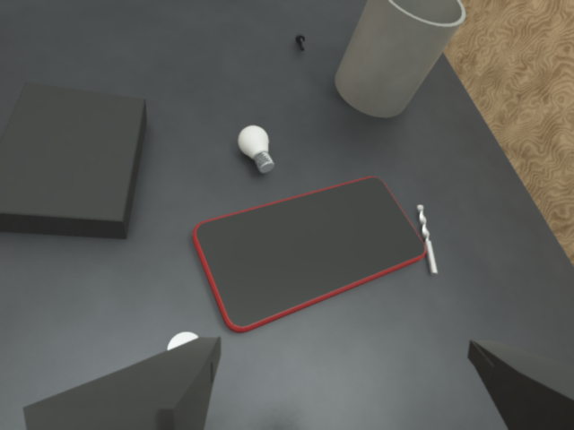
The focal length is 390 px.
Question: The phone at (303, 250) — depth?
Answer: 10.2 inches.

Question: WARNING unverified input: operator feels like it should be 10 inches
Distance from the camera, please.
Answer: 10.2 inches.

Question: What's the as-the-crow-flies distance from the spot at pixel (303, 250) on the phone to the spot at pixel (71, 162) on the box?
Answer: 6 inches.

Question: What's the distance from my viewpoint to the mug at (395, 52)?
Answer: 12 inches.

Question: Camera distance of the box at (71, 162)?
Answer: 9.1 inches.

